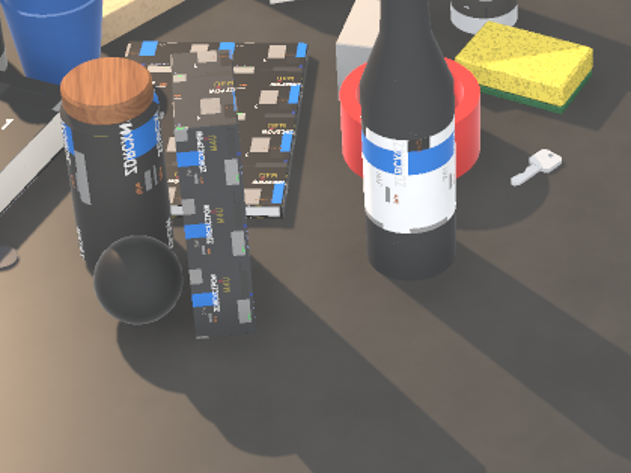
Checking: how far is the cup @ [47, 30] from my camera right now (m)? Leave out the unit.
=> 1.54
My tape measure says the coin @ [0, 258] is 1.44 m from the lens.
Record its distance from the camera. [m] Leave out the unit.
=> 1.44
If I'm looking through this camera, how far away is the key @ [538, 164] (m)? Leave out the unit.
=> 1.49
